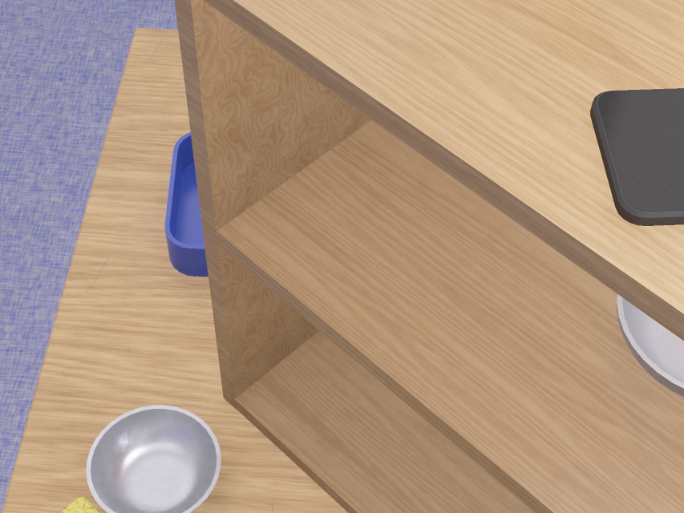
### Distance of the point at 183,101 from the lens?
About 1081 mm.

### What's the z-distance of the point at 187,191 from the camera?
About 1008 mm.

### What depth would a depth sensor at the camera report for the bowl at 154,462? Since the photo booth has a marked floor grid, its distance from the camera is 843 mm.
843 mm.

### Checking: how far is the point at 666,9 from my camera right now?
About 540 mm.

